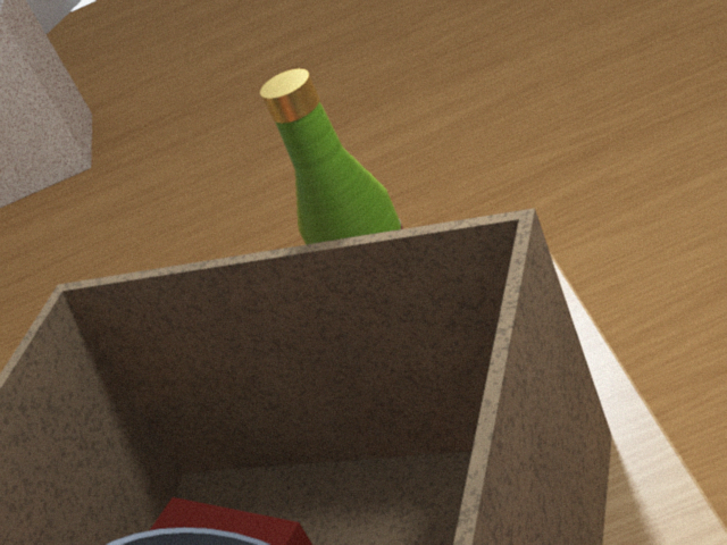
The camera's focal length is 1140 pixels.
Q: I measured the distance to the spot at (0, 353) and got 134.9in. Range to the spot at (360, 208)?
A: 32.1in
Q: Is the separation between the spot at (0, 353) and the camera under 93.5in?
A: no
